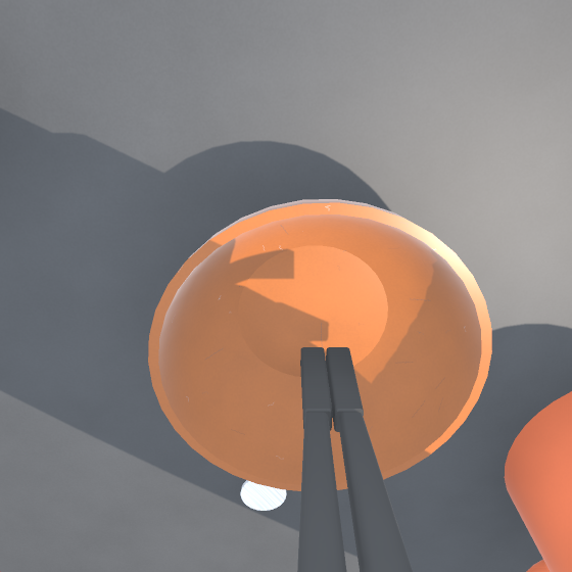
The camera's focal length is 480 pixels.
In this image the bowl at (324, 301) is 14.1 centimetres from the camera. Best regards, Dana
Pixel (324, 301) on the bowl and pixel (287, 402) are 3.5 centimetres apart.
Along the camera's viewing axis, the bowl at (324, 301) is 14.1 centimetres out.
